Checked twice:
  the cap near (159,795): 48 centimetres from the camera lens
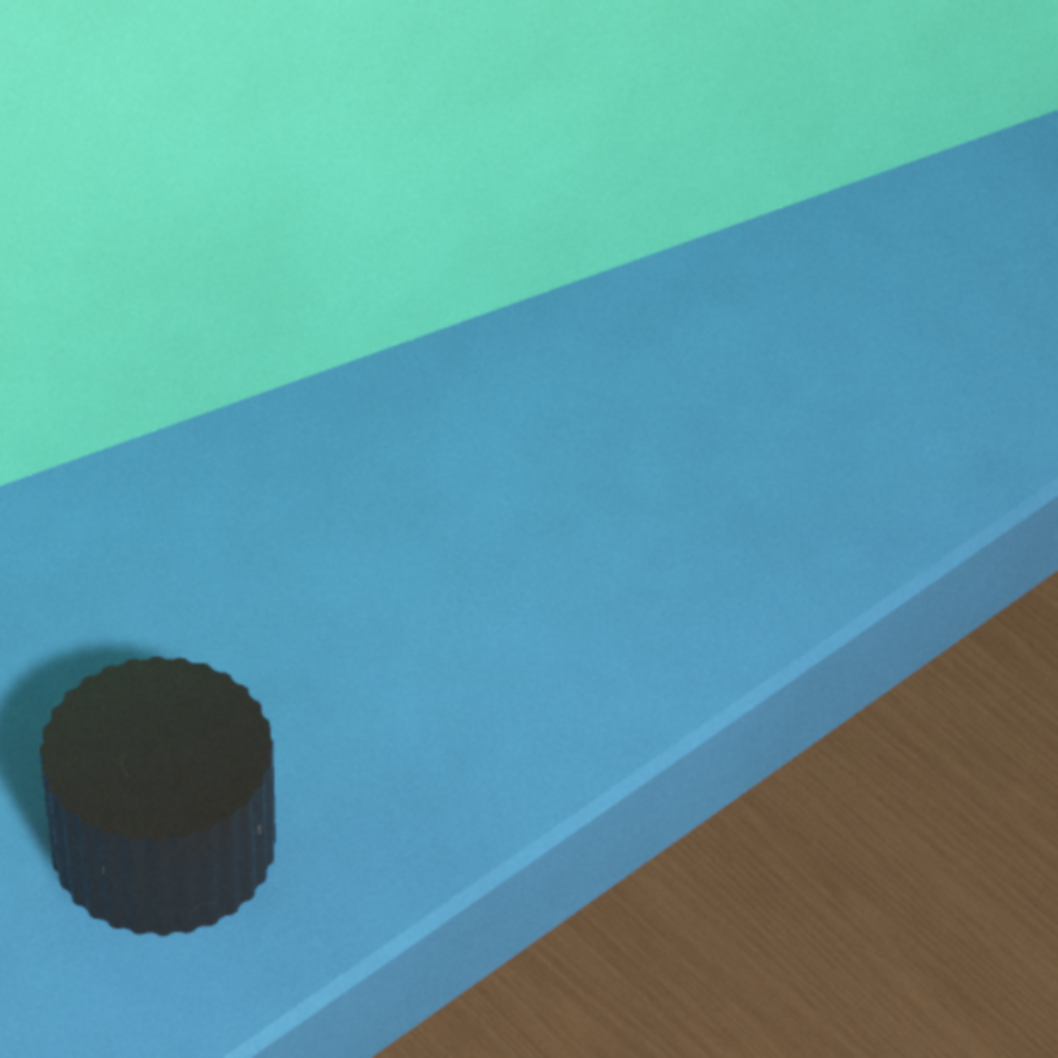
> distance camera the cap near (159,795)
48 centimetres
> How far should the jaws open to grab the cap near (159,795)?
Approximately 3.3 centimetres
